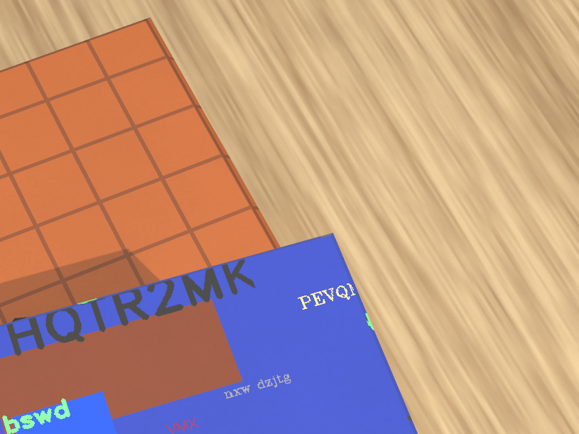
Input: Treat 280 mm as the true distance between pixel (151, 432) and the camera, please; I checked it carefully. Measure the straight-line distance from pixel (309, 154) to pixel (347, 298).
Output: 790 mm
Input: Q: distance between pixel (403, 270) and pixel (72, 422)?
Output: I get 770 mm.
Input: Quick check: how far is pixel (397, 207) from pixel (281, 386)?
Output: I get 784 mm.
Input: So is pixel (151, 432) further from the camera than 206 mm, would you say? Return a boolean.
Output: true
